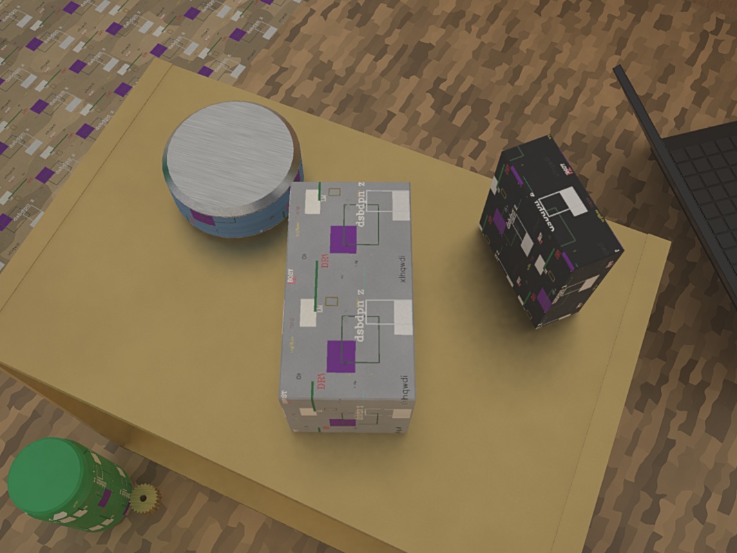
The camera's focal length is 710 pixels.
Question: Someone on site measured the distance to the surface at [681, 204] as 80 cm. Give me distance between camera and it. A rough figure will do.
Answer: 80 cm

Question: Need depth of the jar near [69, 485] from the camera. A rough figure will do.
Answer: about 54 cm

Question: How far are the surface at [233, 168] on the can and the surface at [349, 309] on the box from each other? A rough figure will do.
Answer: about 13 cm

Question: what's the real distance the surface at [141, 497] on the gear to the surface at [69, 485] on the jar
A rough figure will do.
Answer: about 12 cm

